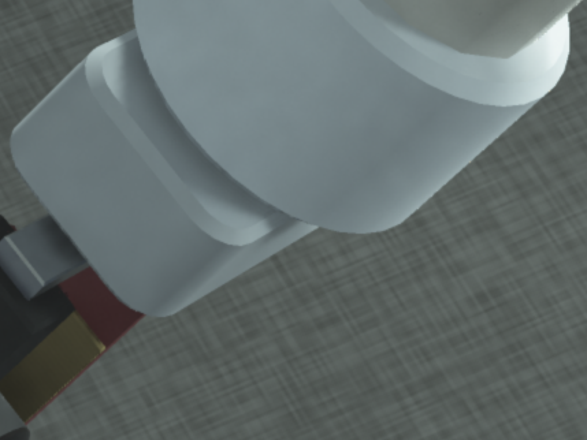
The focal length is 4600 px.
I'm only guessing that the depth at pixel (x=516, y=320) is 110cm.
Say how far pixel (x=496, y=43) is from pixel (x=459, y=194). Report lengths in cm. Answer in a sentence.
They're about 47cm apart.
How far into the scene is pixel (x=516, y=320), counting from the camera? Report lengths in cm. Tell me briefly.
128.3cm.
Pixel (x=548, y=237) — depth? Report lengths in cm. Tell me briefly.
Looks like 130cm.
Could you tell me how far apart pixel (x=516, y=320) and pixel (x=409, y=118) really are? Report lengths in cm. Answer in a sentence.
It comes to 44.9cm.
